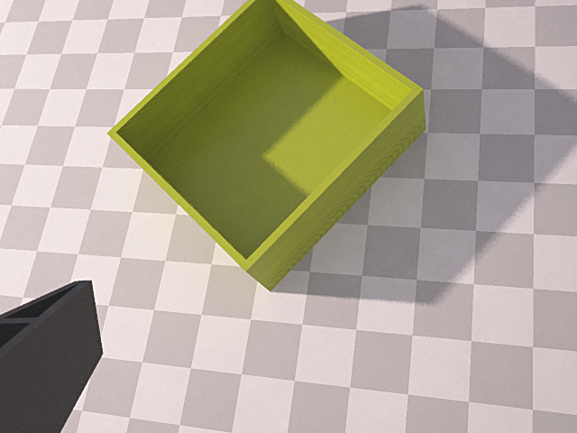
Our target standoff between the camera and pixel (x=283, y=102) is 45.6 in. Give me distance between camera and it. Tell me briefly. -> Estimated at 13.5 in.
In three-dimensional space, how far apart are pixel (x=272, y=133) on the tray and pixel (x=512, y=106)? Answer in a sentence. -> I'd say 5.3 in.
